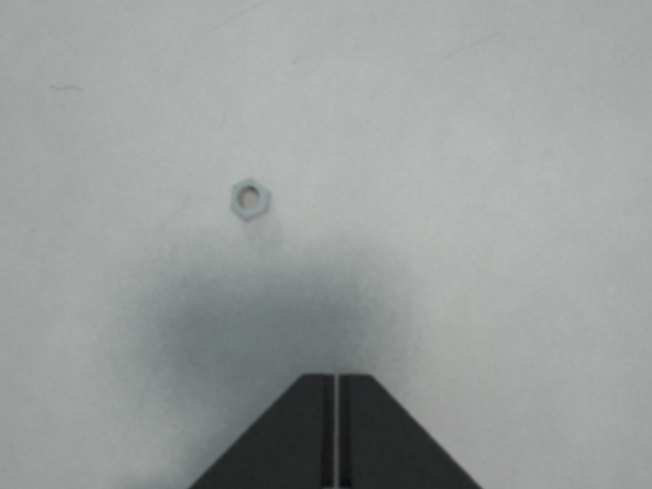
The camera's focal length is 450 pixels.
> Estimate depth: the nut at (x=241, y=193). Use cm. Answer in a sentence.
It's roughly 12.5cm from the lens.
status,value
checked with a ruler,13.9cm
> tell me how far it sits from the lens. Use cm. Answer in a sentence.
It's 13.9cm.
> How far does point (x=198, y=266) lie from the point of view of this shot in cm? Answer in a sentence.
It's 14.3cm away.
